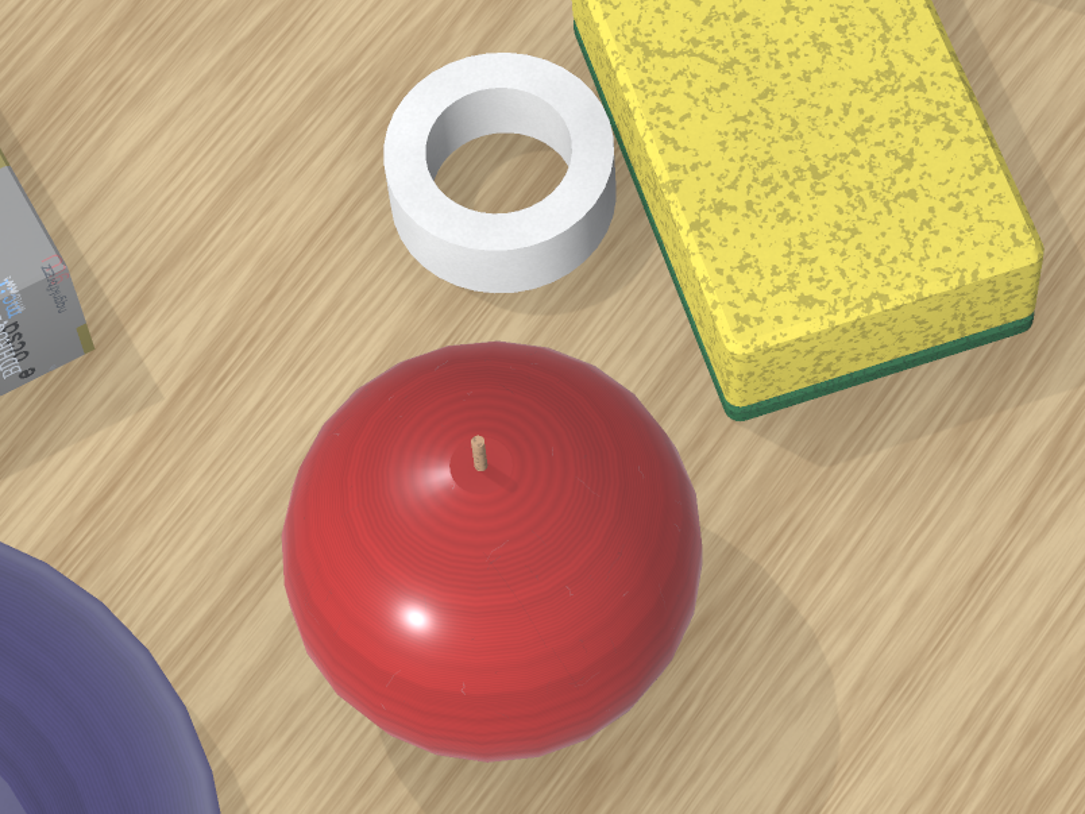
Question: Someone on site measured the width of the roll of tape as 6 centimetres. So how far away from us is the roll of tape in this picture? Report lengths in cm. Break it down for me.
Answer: Real size = 6.0 cm (given)
Edges: (385, 178), (615, 167)
Size in pixels = √((615 - 385)² + (178 - 167)²) = 230 px
Focal length ≈ 3590 px
Depth = focal length × real size / size in pixels = 3590 × 6.0 / 230 = 93.7 cm
